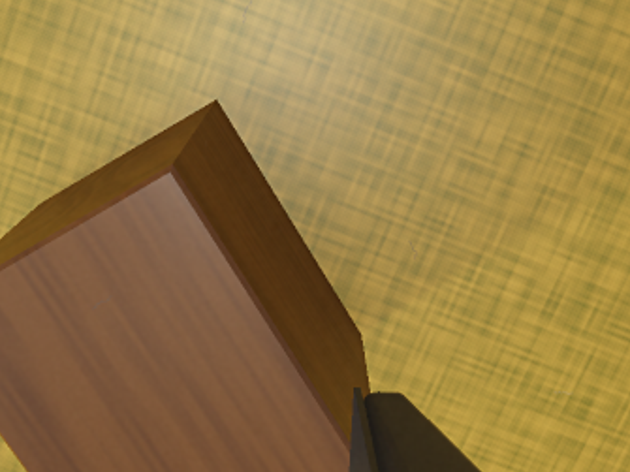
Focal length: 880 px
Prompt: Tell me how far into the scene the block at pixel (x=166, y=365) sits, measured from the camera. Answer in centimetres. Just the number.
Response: 14.9

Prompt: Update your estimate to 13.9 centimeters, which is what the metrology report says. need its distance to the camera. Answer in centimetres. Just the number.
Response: 13.9

